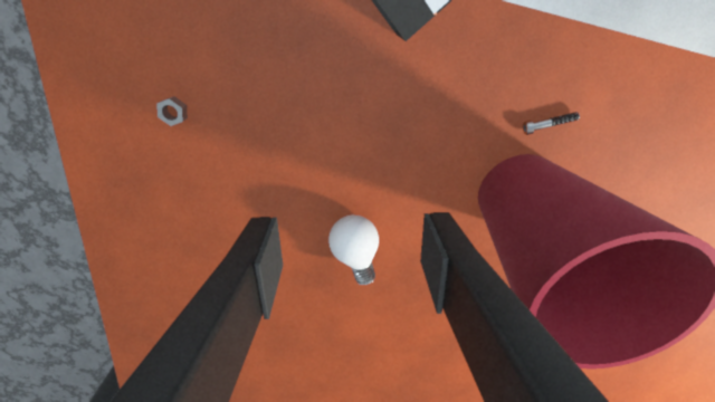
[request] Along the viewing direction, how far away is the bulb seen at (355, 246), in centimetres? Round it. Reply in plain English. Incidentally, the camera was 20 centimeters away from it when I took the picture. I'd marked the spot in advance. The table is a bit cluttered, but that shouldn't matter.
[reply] The bulb seen at (355, 246) sits 20 centimeters from the camera.
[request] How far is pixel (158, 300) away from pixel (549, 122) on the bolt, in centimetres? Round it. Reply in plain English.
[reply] The distance from pixel (549, 122) on the bolt to pixel (158, 300) is 28 centimeters.
